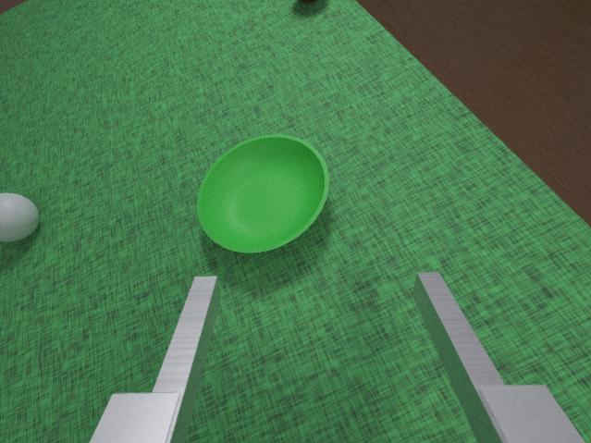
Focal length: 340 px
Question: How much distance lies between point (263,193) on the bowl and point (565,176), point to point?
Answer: 115.5 cm

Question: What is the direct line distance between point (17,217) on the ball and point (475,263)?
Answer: 35.4 cm

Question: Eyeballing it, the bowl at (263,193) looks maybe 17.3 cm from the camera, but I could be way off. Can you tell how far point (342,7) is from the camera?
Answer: 35.2 cm

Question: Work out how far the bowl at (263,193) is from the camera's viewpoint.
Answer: 26.3 cm

